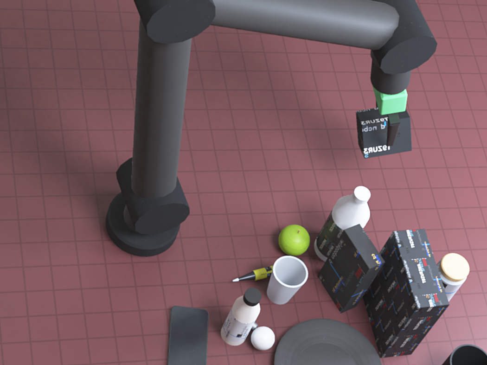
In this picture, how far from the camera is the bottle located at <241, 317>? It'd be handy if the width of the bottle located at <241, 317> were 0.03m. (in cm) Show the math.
Real span ≈ 4.6 cm
Opposite edges: (230, 310), (254, 322)
Span in the image = √((254 − 230)² + (322 − 310)²) = 27 px
Focal length ≈ 1330 px
Depth = focal length × real span / span in the image = 1330 × 4.6 / 27 = 226.6 cm
